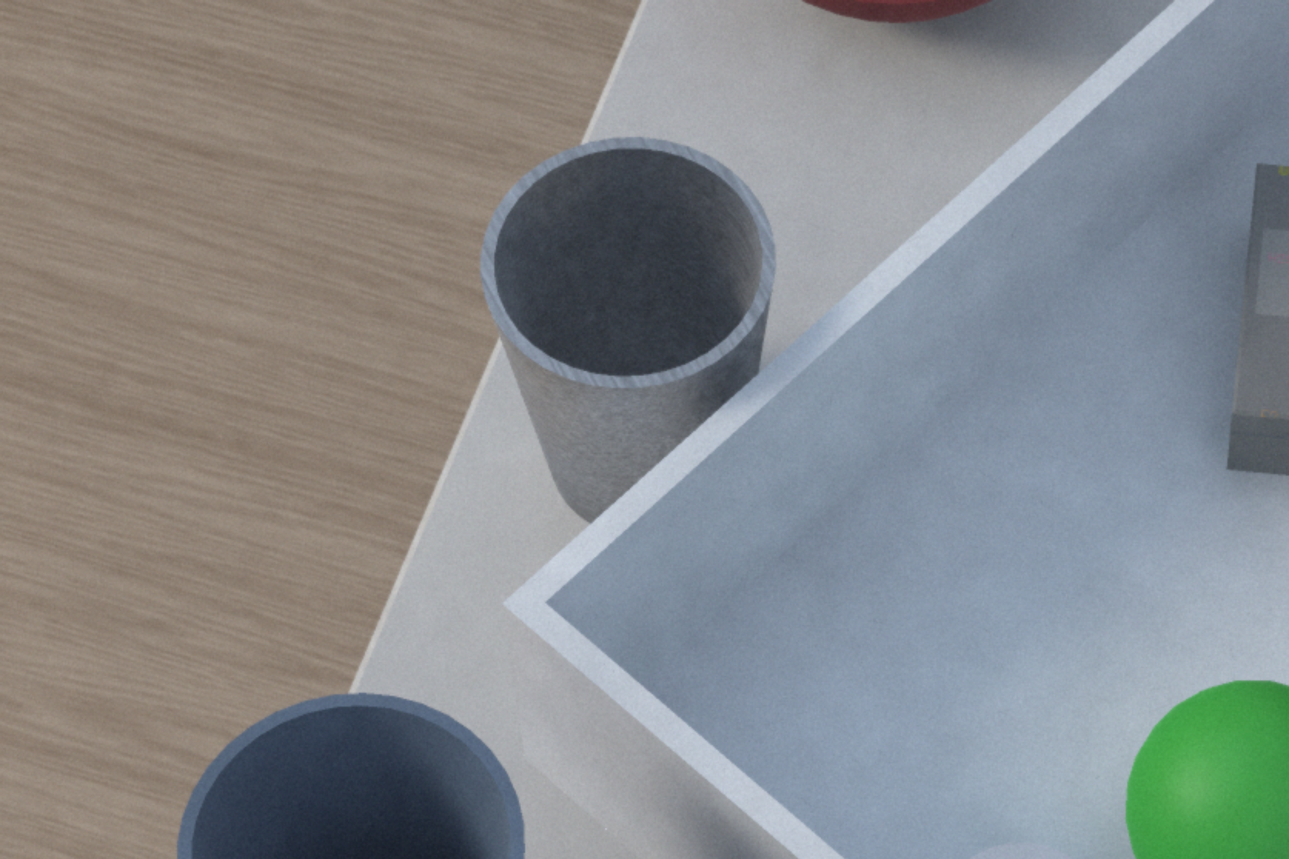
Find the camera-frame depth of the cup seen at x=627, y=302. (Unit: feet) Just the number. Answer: 4.2
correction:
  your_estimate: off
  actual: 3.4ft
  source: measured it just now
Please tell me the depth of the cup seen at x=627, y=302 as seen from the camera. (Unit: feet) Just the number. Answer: 3.4
